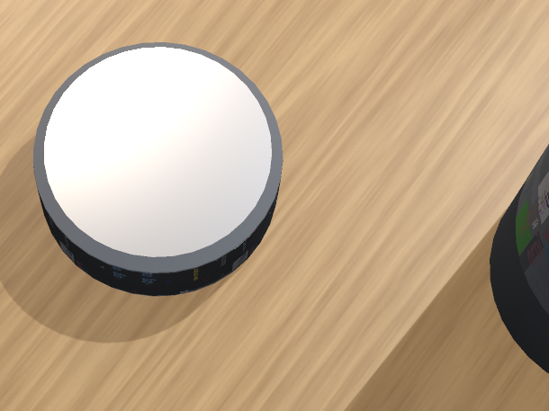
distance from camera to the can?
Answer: 18 in
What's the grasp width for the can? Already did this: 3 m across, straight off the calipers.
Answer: 3 m can't be right. It looks like about 3 in.
